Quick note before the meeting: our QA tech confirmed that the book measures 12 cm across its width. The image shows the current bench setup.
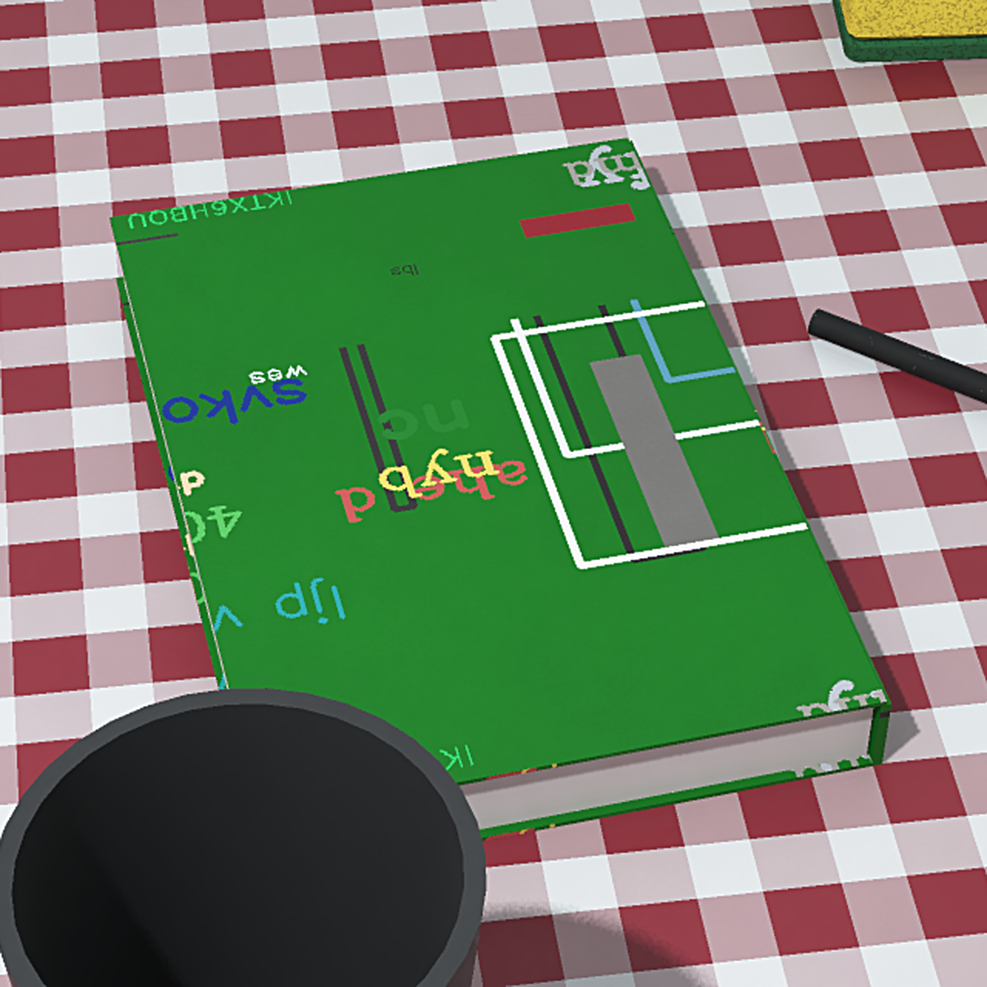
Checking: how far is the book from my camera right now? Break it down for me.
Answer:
True span ≈ 12.0 cm (given)
Edges: (184, 551), (768, 438)
Span in the image = √((768 - 184)² + (551 - 438)²) = 595 px
Focal length ≈ 3000 px
Depth = focal length × true span / span in the image = 3000 × 12.0 / 595 = 60.5 cm
